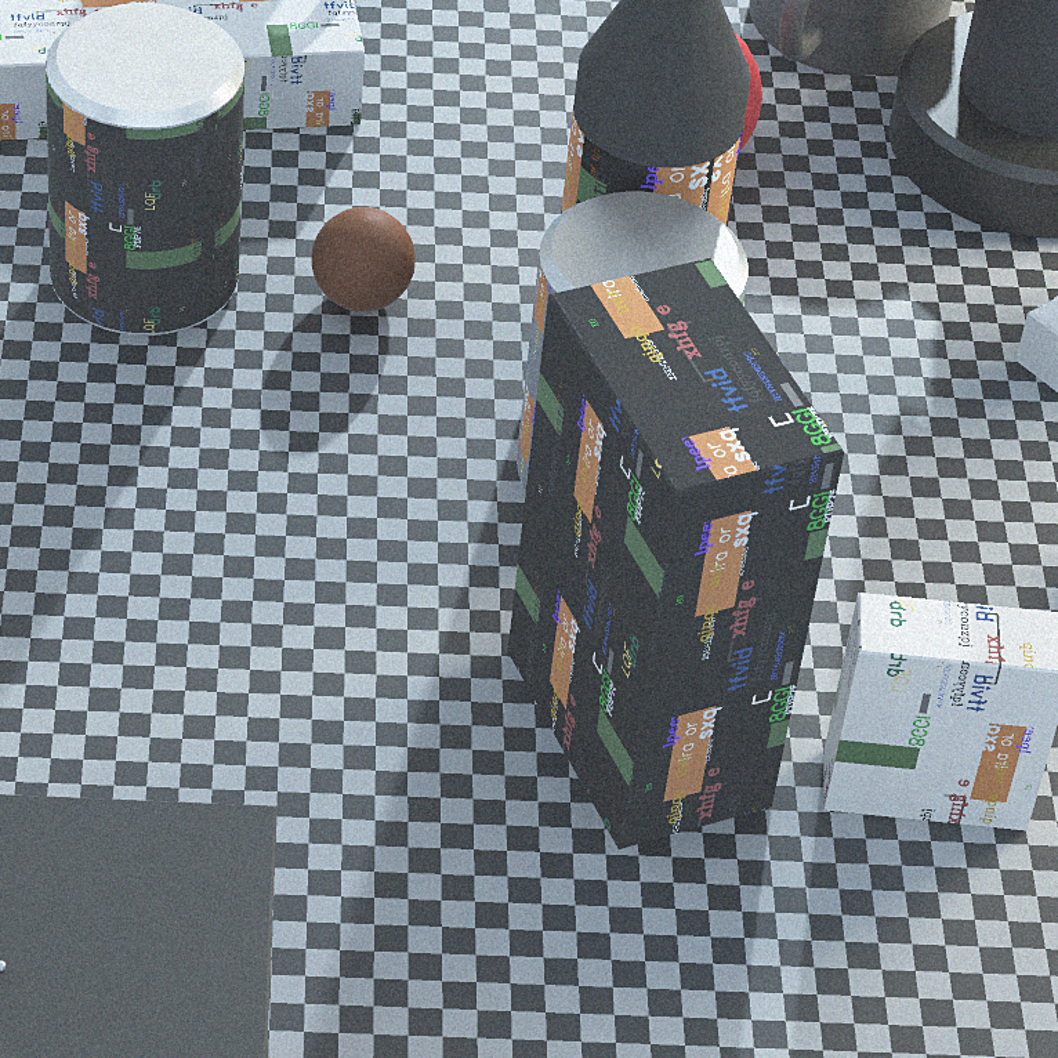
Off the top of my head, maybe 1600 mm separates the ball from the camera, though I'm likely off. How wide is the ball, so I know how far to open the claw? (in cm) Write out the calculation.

Distance from the camera ~ 133.0 cm
Opposite edges: (326, 296), (399, 223)
Apparent span = sqrt((399 - 326)**2 + (296 - 223)**2) = 103 px
Focal length ~ 3440 px
Physical span = distance from the camera * apparent span / focal length = 133.0 * 103 / 3440 = 4.0 cm
